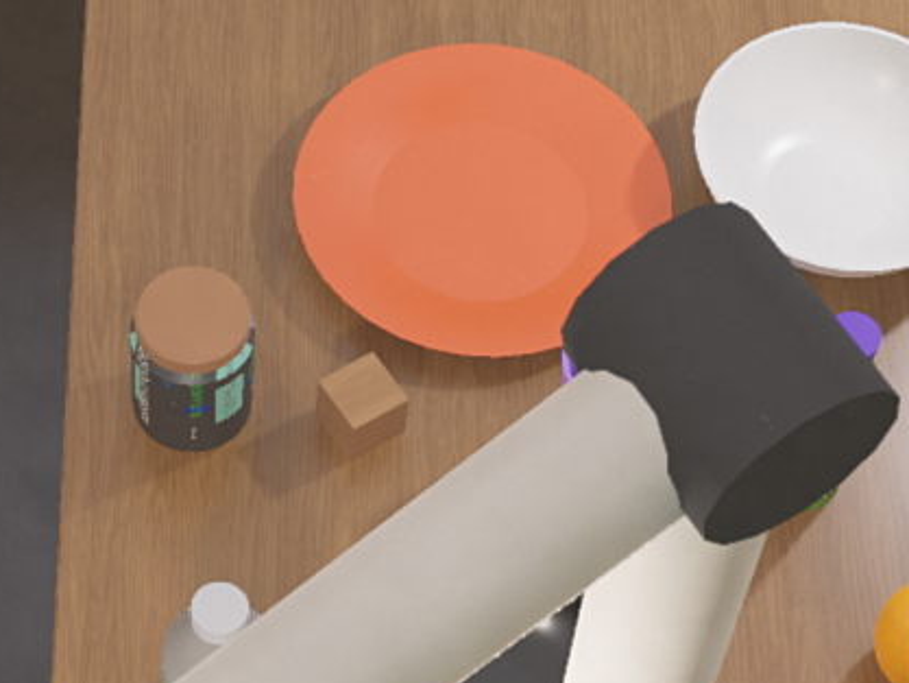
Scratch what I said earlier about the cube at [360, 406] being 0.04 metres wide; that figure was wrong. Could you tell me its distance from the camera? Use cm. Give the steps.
Real span: about 5.0 cm
Opposite edges: (326, 426), (397, 385)
Span in pixels = sqrt((397 - 326)^2 + (426 - 385)^2) = 82 px
Focal length: about 2710 px
Distance from the camera = focal length * real span / span in pixels = 2710 * 5.0 / 82 = 165.2 cm
